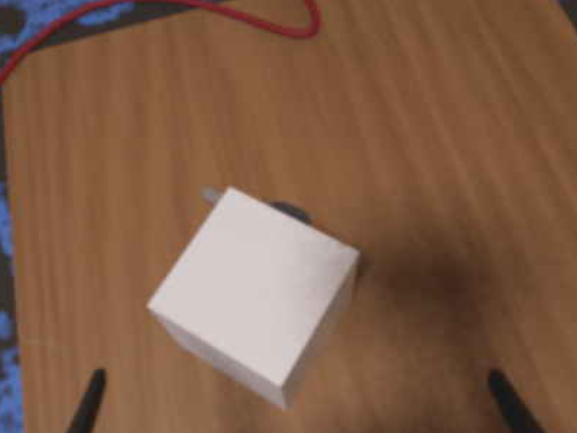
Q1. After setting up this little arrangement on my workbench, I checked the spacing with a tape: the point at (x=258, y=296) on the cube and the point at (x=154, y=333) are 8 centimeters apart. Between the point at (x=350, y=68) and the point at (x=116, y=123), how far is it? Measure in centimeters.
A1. 13.5 cm

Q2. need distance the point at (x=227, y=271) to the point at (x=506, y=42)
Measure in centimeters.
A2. 21.8 cm

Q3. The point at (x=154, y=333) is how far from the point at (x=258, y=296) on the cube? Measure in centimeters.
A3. 8 cm

